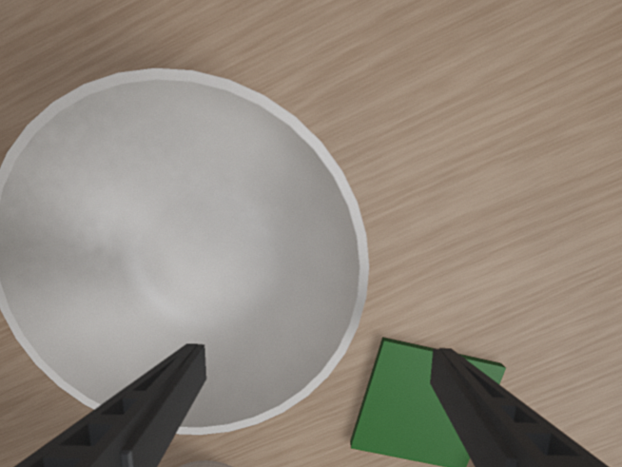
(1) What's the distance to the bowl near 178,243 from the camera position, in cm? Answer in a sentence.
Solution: I'd estimate 13.4 cm.
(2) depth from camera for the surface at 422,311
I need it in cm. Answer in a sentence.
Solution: That's 14.3 cm.
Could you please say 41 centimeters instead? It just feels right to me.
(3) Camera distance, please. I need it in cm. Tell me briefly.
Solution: About 14.3 cm.
